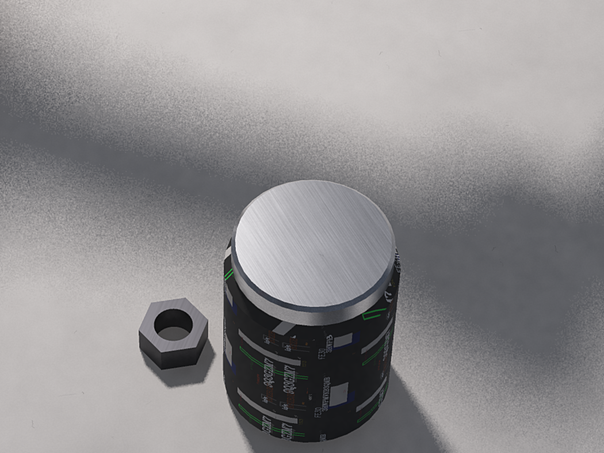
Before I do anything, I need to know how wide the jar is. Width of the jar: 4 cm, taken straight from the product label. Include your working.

True size ≈ 4.0 cm (from the question)
No estimate is needed, so the answer is 4.0 cm.
